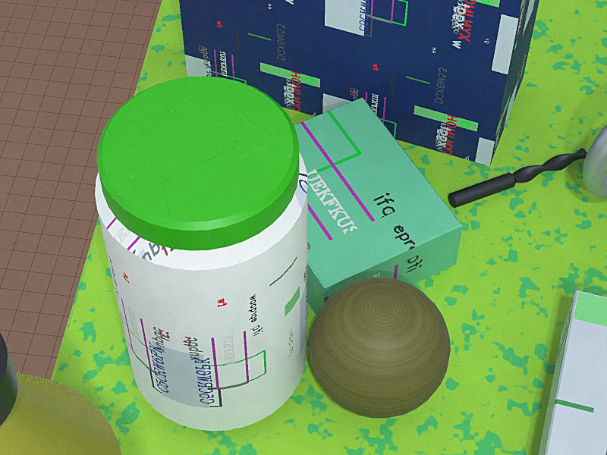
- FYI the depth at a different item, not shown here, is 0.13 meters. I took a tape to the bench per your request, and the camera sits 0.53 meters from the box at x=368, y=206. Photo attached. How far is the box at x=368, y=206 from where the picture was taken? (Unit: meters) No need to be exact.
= 0.53
